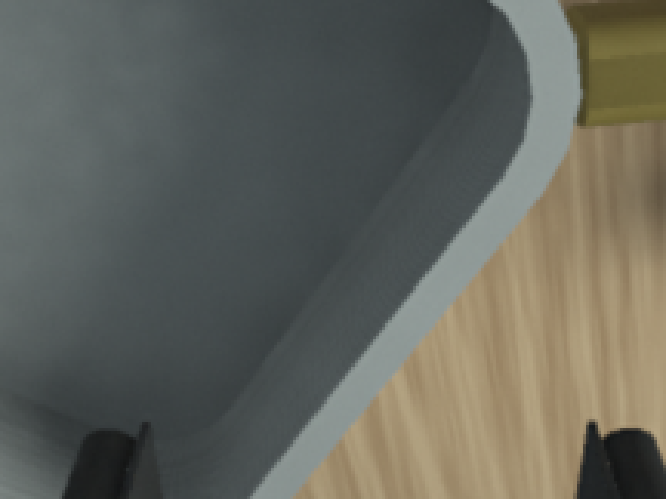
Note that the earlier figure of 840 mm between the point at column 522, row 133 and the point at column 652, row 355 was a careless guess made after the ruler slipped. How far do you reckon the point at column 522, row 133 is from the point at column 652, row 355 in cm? 10.6
